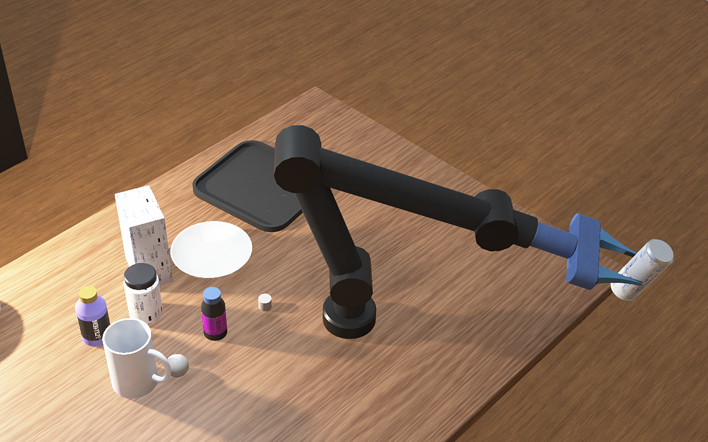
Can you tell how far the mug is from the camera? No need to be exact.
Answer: Close to 6 feet.
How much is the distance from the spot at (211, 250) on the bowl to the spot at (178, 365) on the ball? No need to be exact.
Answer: Approximately 1 foot.
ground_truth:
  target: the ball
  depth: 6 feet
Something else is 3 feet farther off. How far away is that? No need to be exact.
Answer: That comes to 9 feet.
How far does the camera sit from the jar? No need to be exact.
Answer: 6 feet.
